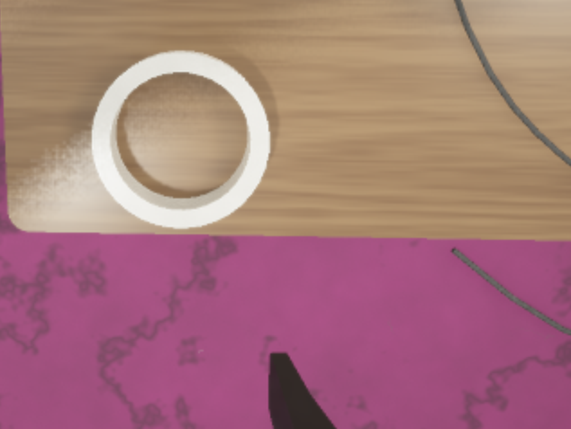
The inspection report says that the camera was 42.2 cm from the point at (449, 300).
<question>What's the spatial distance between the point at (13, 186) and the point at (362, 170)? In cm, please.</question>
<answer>20.3 cm</answer>
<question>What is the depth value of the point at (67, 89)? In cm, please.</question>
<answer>35.7 cm</answer>
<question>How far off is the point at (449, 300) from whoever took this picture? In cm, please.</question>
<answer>42.2 cm</answer>
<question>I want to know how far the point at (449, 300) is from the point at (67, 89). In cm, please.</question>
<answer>25.6 cm</answer>
